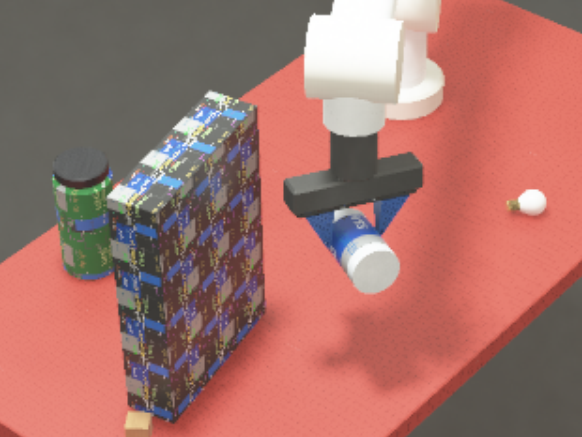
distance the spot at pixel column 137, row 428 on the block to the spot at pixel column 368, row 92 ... 0.43 m
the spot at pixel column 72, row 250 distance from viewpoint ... 2.21 m
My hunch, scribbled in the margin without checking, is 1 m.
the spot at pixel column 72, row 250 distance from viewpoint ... 2.21 m
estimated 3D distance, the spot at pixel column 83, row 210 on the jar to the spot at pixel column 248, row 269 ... 0.2 m
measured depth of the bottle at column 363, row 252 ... 1.99 m
